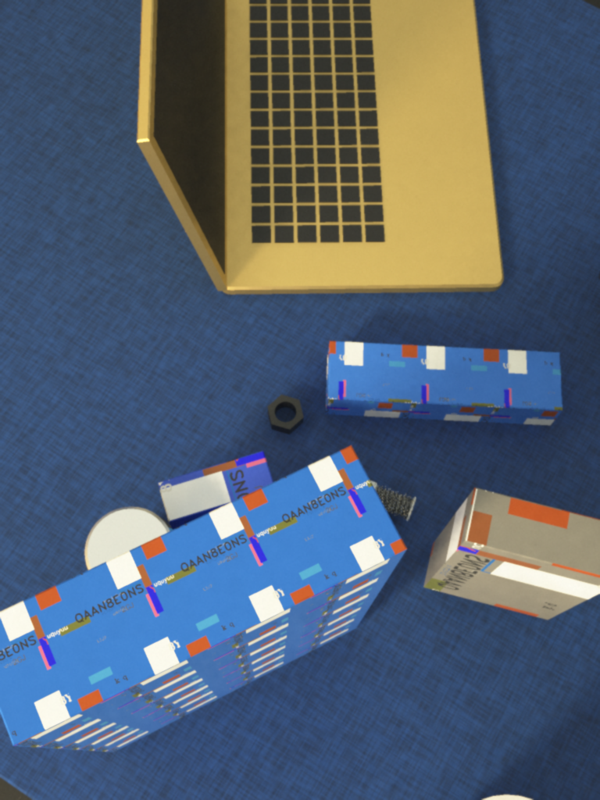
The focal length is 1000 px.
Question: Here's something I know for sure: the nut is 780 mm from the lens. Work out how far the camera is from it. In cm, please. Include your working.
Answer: Distance ≈ 78.0 cm (given)
Answer: 78.0 cm
